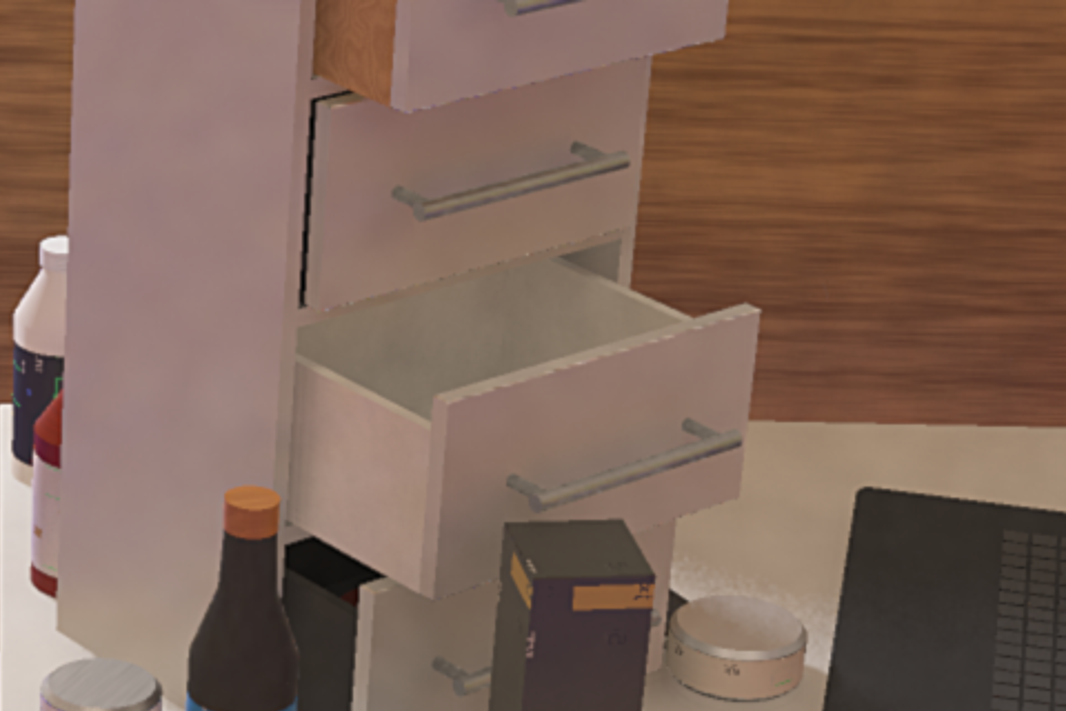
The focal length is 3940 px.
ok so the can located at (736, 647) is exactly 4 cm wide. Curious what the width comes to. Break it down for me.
Actual size ~ 4.0 cm (given)
So the width is 4.0 cm.
